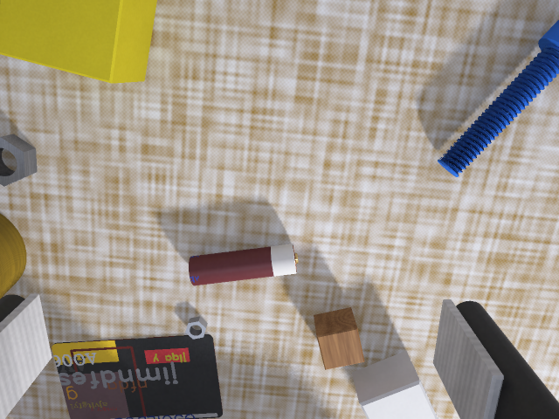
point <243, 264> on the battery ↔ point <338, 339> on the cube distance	5.8 cm
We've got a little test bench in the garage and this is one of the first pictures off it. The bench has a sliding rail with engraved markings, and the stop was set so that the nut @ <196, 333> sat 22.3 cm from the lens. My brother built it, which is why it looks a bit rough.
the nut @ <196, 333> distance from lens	22.3 cm
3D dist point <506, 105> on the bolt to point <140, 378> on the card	22.3 cm
